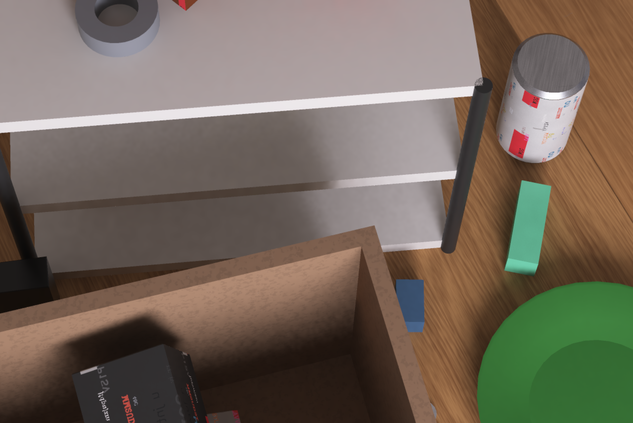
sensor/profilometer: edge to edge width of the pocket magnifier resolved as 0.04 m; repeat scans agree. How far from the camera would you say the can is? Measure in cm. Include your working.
Actual size ≈ 6.4 cm
Edge pixels: (505, 86), (577, 110)
Size in the image = √((577 − 505)² + (110 − 86)²) = 76 px
Focal length ≈ 1560 px
Distance = focal length × actual size ÷ size in the image = 1560 × 6.4 ÷ 76 = 131.4 cm
